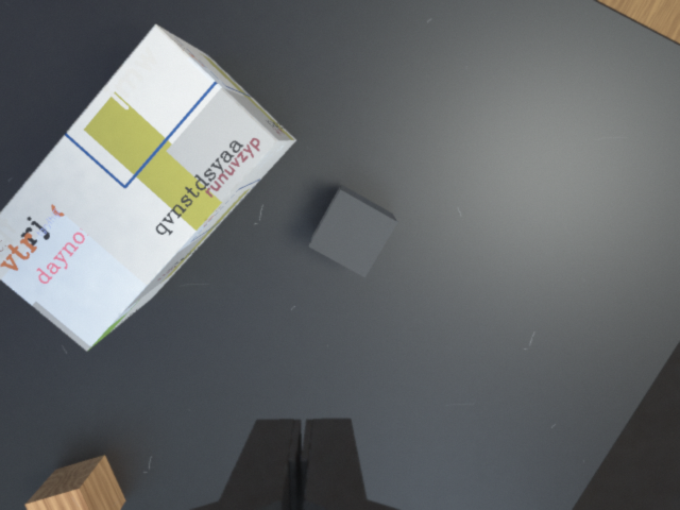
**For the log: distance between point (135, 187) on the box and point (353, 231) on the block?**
4.7 inches.

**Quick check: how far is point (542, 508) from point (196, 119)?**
13.6 inches.

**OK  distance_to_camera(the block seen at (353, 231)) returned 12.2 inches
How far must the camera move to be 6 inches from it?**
6.2 inches.

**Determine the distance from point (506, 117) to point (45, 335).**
12.8 inches.

